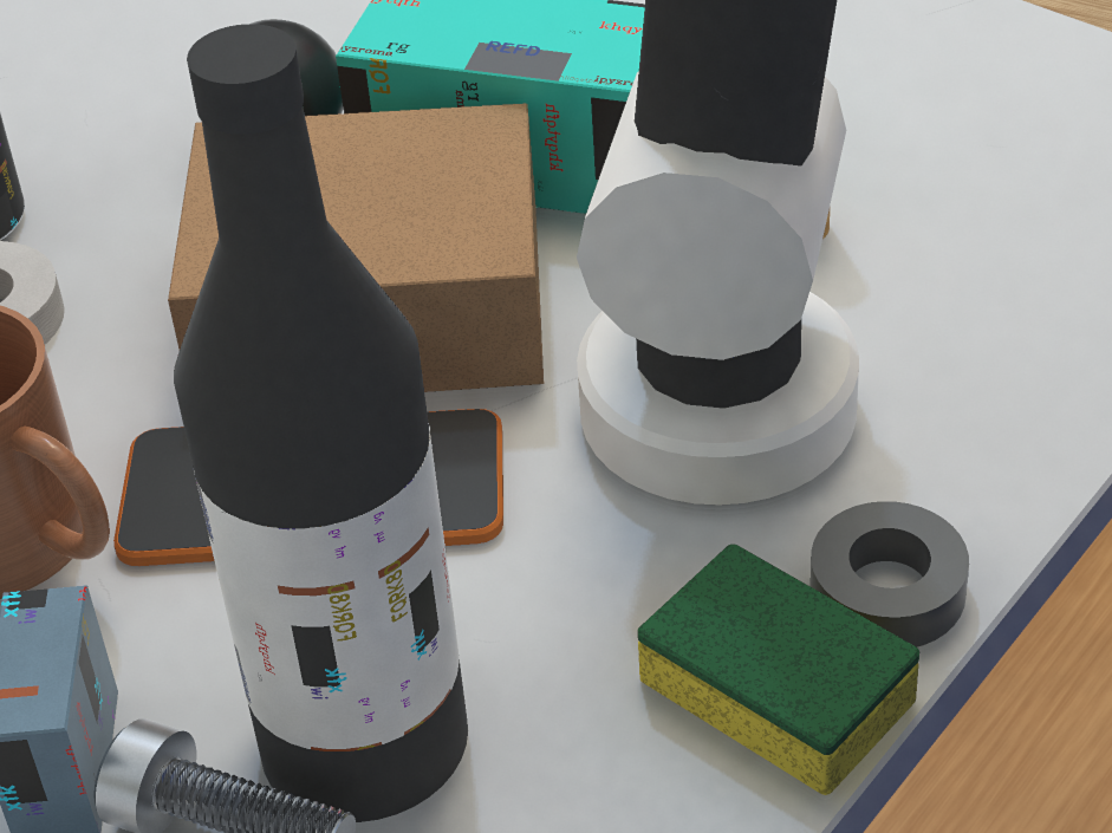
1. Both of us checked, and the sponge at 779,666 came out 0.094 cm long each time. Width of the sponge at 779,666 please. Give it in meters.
0.063 m
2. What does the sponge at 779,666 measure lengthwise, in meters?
It looks closer to 0.094 m, so I'd double-check that 0.094 cm.
